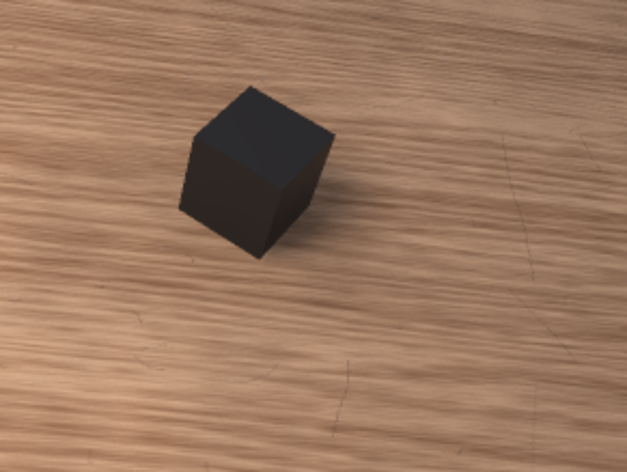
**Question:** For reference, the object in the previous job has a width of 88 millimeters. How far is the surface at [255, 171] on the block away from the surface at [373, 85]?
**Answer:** Around 110 millimeters.

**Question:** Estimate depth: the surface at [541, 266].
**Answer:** Around 335 millimeters.

